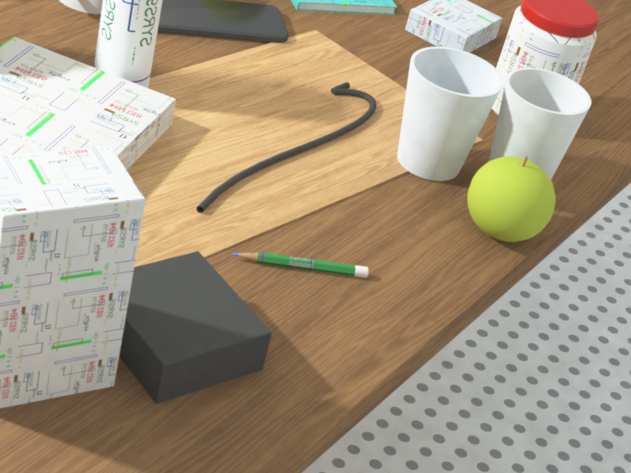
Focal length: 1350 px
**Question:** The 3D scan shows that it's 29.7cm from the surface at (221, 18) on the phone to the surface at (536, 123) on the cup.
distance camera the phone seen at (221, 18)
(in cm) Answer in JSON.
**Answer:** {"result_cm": 109.6}

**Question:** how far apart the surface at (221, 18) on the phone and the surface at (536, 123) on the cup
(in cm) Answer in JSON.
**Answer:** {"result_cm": 29.7}

